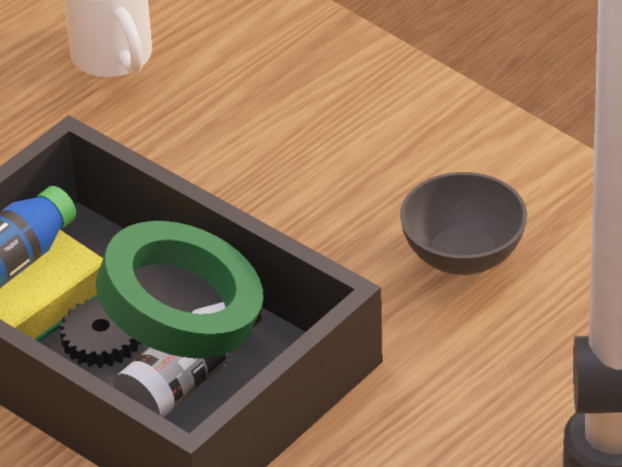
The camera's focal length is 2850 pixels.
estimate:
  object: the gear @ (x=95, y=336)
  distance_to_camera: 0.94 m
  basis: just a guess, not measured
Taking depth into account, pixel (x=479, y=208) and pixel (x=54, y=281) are 0.32 m apart.
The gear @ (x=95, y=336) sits 2.04 m from the camera.
